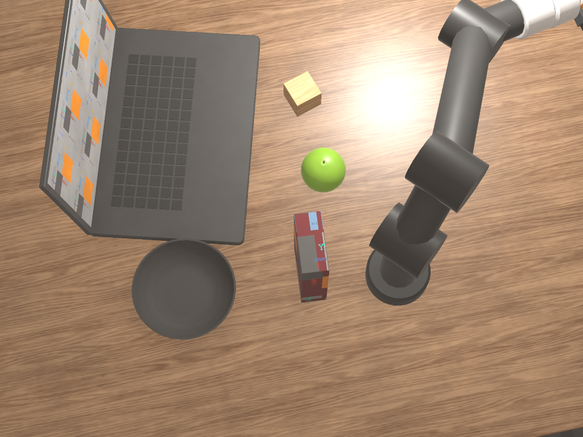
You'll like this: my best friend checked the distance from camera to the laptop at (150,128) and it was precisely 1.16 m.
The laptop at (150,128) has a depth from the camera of 1.16 m.
